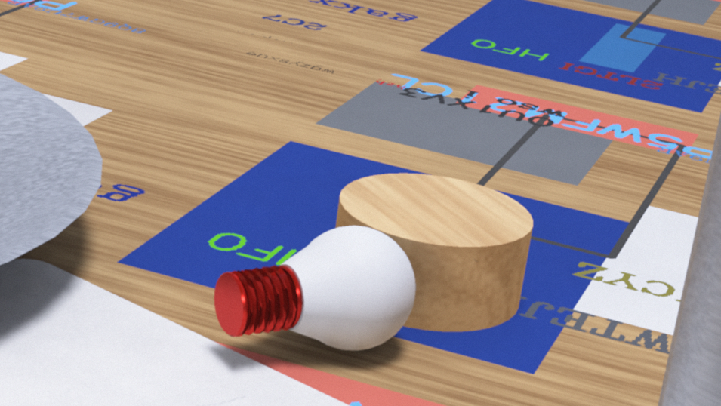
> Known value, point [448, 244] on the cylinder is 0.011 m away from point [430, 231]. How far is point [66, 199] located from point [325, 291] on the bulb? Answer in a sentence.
I get 0.093 m.
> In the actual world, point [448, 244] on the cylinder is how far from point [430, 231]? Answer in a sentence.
It's 0.011 m.
